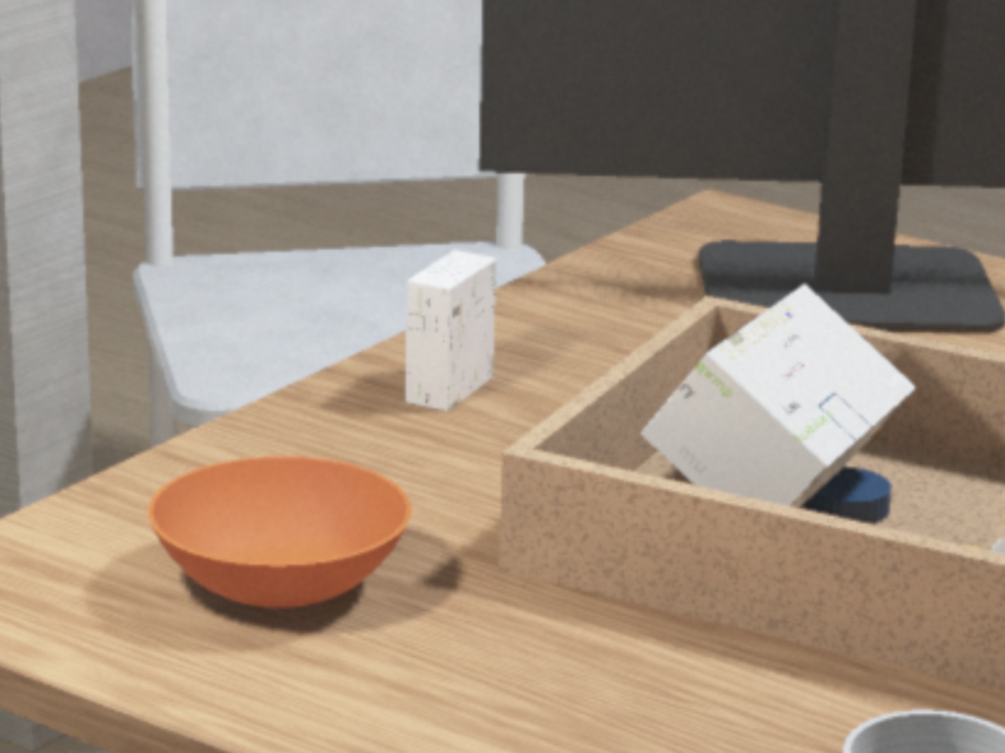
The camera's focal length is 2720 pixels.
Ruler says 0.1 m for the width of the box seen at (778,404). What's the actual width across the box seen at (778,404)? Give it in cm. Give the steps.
Actual size = 10.0 cm (given)
There's nothing to calculate: the width is 10.0 cm.
